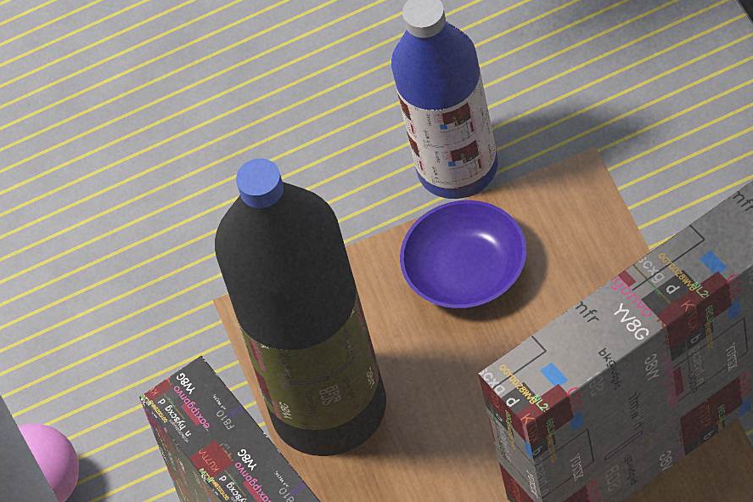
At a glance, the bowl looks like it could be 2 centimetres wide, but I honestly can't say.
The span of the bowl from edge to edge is 9 centimetres.
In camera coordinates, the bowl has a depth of 266 centimetres.
